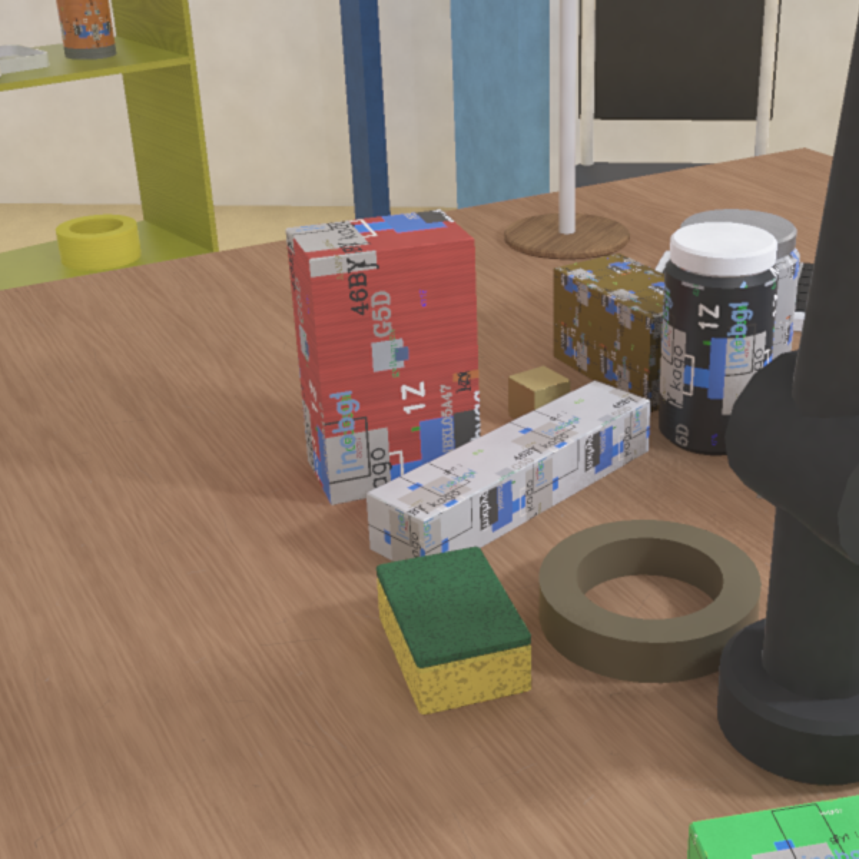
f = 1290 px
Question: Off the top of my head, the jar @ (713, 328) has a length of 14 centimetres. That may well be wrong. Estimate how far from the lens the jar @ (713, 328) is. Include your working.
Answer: True size ~ 14.8 cm
Opposite edges: (713, 455), (723, 221)
Size in the image = sqrt((723 - 713)**2 + (455 - 221)**2) = 234 px
Depth = focal length * true size / size in the image = 1290 * 14.8 / 234 = 81.6 cm
